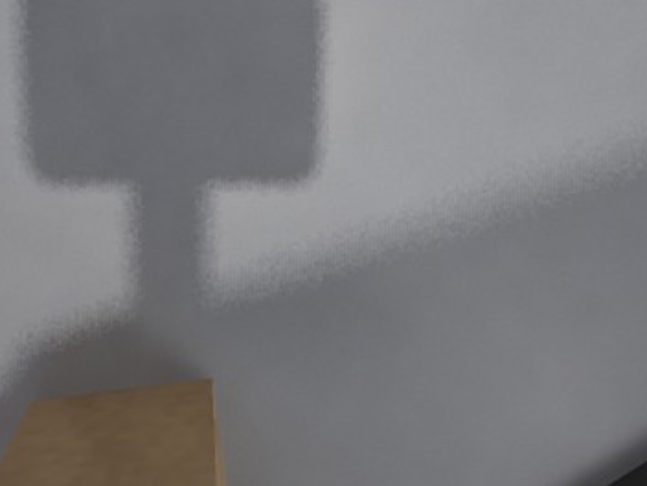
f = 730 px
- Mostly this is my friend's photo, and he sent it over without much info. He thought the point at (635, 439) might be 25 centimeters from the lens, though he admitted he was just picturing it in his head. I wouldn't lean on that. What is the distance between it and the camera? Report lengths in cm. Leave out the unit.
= 16
